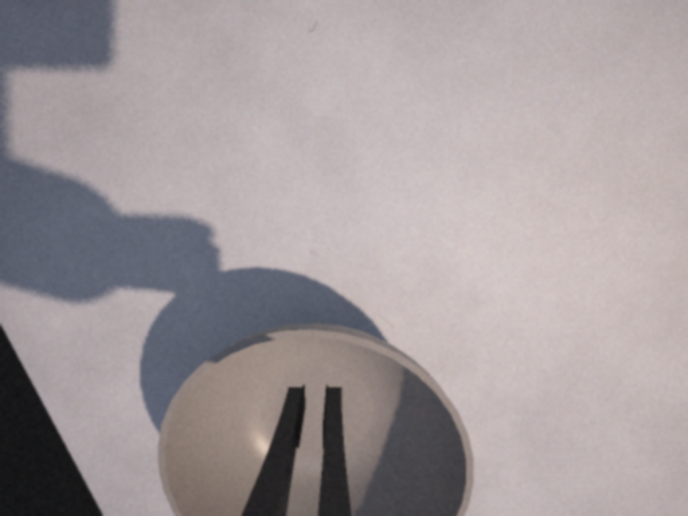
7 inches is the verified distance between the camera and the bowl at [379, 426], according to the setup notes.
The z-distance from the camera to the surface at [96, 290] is 7 inches.
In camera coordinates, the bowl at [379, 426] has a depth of 7 inches.
